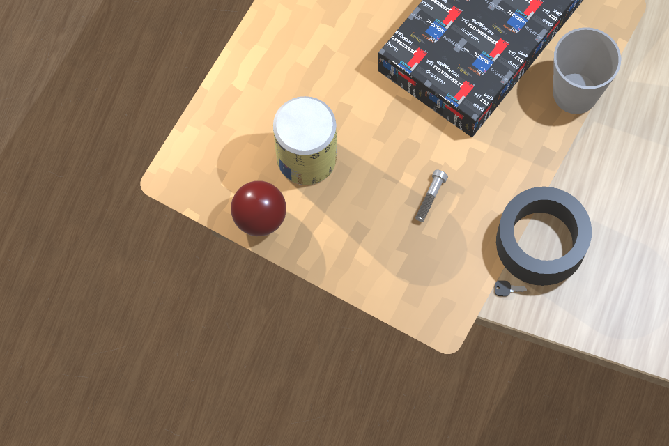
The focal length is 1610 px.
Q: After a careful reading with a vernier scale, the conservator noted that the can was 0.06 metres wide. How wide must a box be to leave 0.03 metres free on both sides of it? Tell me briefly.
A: Going by the figure you gave, it's 0.12 metres.
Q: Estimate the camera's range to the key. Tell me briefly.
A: 1.61 metres.
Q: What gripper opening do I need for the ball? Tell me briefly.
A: 0.05 metres wide.
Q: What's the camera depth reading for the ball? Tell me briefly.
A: It's 1.59 metres away.
